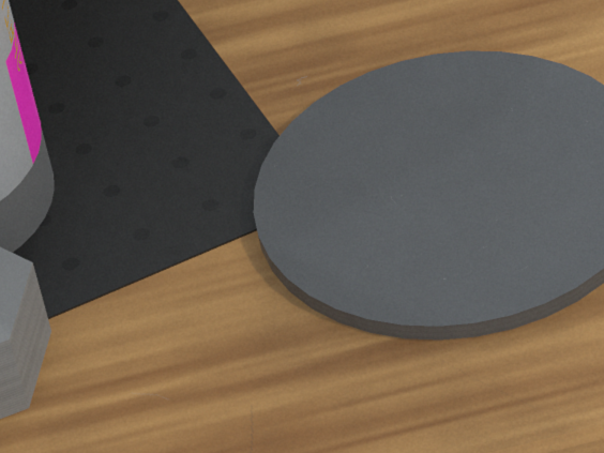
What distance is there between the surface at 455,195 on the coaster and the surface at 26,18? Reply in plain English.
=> 5 inches
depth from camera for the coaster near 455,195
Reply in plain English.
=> 27.9 inches, roughly.
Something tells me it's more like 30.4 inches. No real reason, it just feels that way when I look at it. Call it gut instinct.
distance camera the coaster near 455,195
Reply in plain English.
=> Depth: 27.9 inches.
